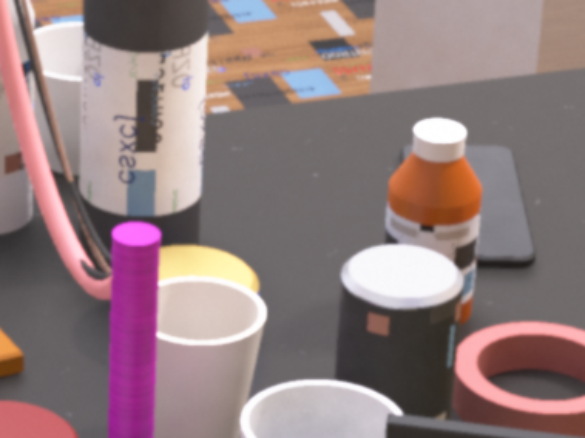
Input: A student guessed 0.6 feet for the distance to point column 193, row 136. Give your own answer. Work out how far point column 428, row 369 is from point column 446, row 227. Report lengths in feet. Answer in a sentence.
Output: The distance from point column 428, row 369 to point column 446, row 227 is 0.6 feet.
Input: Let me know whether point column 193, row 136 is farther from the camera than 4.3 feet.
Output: Yep.
